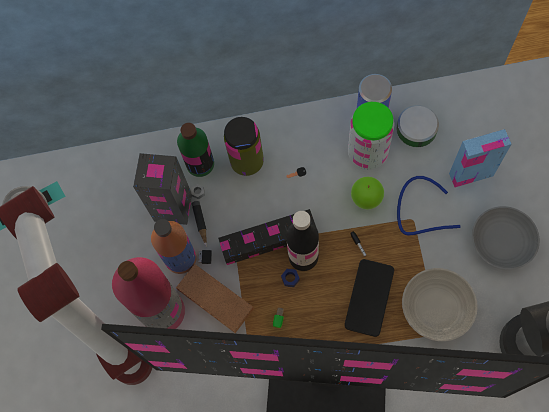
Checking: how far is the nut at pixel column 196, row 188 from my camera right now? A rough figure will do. 1.6 m.
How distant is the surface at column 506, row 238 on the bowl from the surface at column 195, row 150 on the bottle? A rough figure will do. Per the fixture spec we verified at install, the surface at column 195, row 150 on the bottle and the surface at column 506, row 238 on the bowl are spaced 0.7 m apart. 0.7 m.
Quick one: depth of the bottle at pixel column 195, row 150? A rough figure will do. 1.64 m.
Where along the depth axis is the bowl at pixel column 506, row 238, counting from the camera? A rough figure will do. 1.67 m.
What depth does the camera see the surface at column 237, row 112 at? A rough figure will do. 2.18 m.
